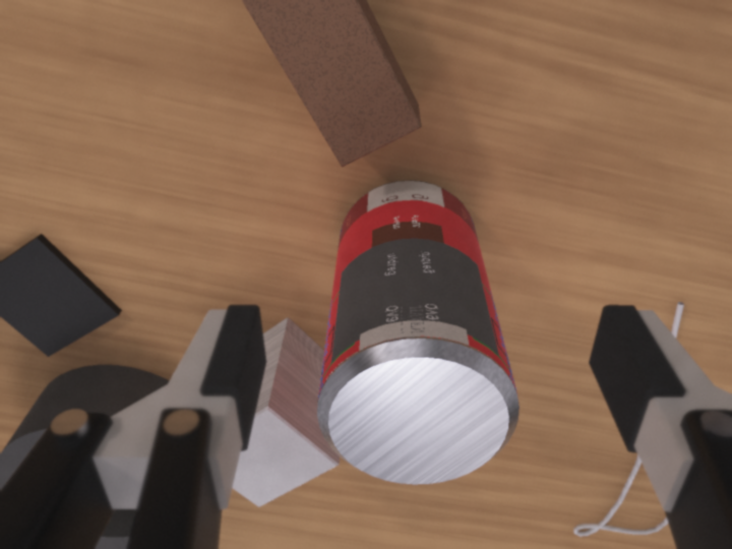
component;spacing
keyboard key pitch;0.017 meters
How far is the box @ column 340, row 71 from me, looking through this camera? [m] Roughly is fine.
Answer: approximately 0.22 meters
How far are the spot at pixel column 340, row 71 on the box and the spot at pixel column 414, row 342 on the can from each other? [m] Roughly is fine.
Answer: approximately 0.11 meters
